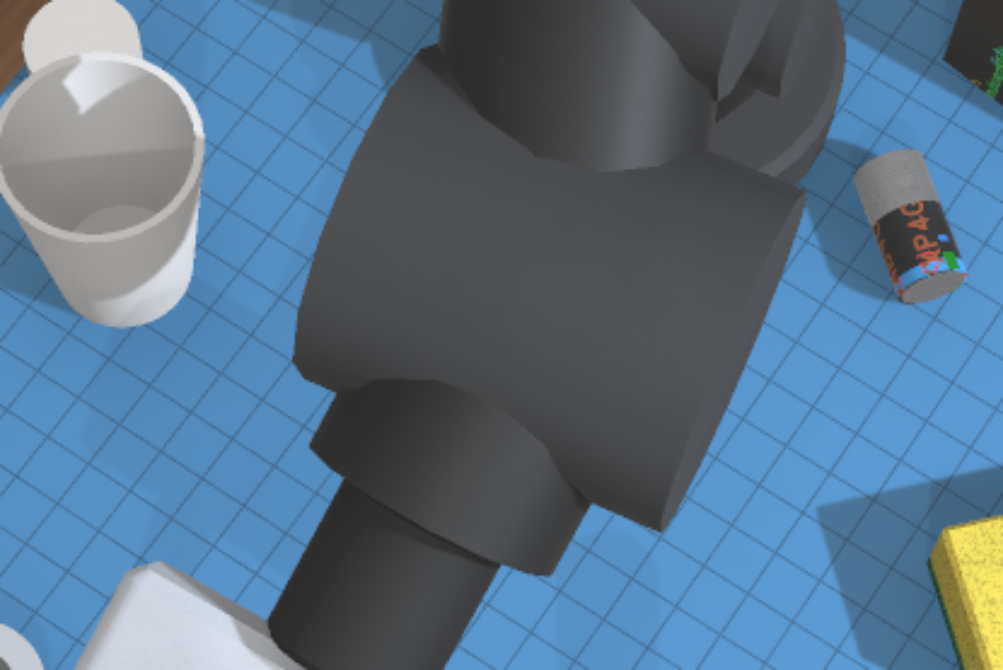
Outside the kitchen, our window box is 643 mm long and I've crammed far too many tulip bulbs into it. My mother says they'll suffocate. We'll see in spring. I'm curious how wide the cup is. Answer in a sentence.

It's about 67 mm across.

